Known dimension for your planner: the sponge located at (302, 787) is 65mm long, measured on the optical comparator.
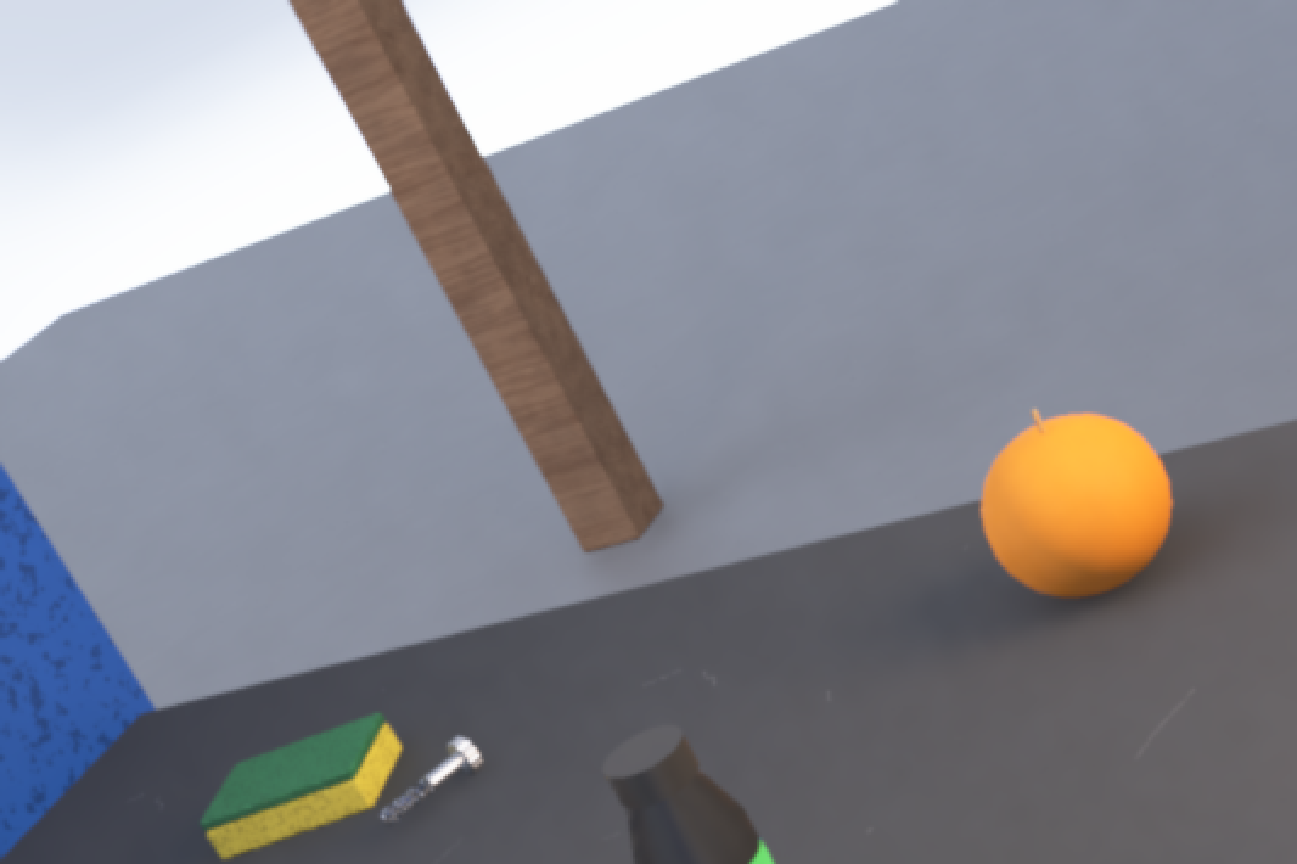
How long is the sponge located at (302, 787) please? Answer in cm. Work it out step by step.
Real size: about 6.5 cm (as stated)
So the length is 6.5 cm.
